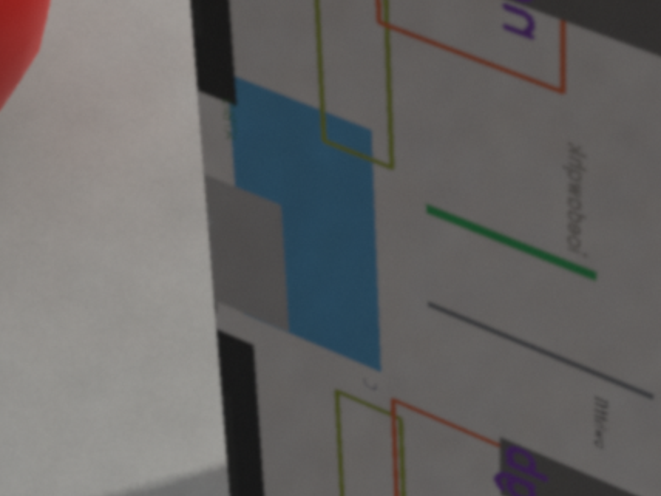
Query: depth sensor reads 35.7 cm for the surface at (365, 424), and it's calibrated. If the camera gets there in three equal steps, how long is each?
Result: Going by the figure you gave, it's 11.9 cm.
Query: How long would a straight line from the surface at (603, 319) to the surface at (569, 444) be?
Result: It comes to 1.8 cm.
